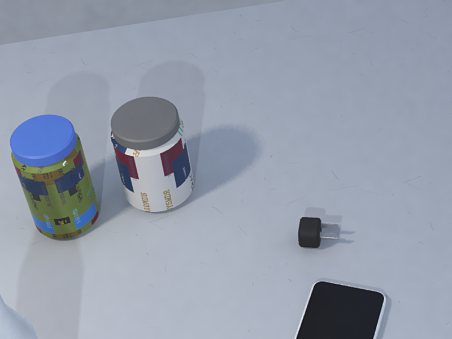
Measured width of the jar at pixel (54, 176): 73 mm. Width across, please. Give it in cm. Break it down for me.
Actual span ≈ 7.3 cm, as given
Answer: 7.3 cm
